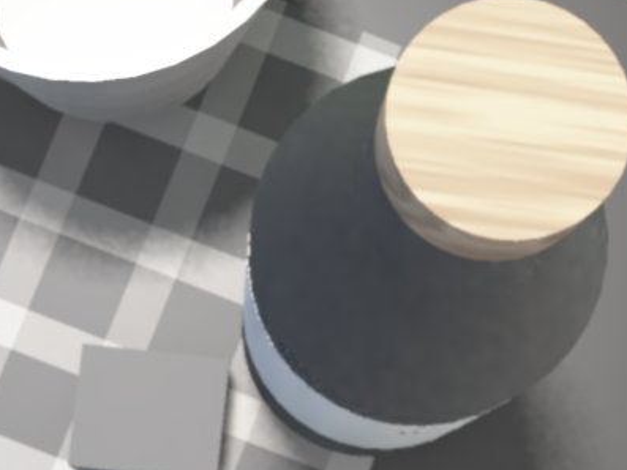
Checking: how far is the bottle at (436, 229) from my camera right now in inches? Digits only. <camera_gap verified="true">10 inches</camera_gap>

10

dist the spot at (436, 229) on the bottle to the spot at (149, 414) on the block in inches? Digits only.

9

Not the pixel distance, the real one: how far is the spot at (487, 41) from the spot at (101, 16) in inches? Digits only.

10

